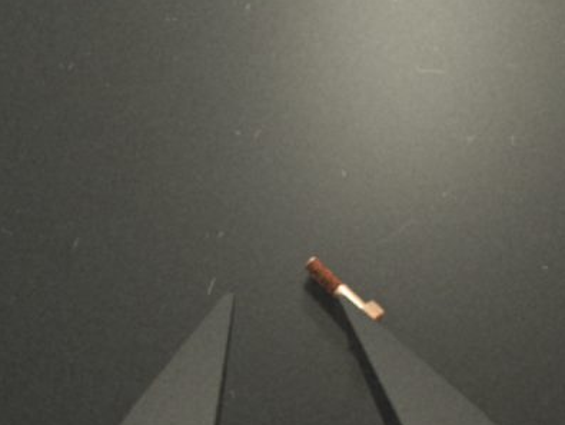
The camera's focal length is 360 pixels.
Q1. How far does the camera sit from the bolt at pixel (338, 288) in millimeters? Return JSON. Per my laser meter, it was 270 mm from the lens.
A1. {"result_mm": 270}

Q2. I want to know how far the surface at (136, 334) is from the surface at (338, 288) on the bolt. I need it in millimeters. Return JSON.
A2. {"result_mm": 186}

